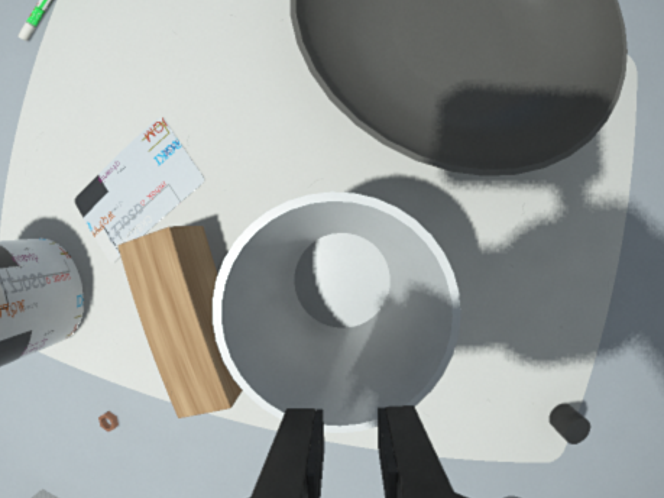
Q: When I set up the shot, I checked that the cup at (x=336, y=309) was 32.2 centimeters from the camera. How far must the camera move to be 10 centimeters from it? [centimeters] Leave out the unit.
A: 22.2
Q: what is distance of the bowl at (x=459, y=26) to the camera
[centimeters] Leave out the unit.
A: 30.3
